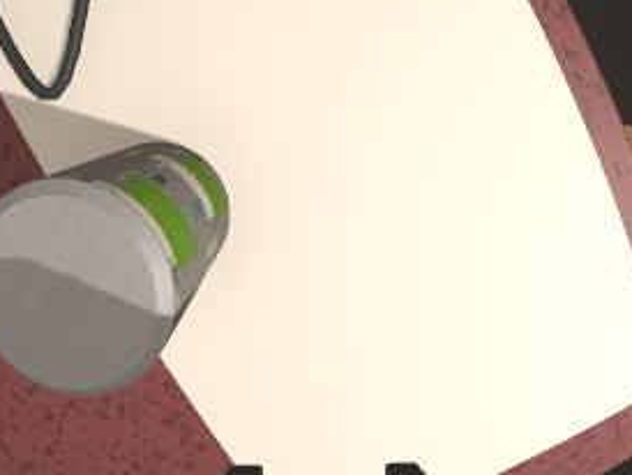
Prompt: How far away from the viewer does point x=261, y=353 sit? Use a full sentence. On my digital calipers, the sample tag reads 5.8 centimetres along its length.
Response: Point x=261, y=353 has a depth from the camera of 29.7 centimetres.

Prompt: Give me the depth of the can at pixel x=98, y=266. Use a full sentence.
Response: The distance from the camera to the can at pixel x=98, y=266 is 16 centimetres.

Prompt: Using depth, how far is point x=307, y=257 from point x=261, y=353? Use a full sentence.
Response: Between point x=307, y=257 and point x=261, y=353, the distance is 5.4 centimetres.

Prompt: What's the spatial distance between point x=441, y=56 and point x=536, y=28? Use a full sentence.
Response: From point x=441, y=56 to point x=536, y=28 it is 4.7 centimetres.

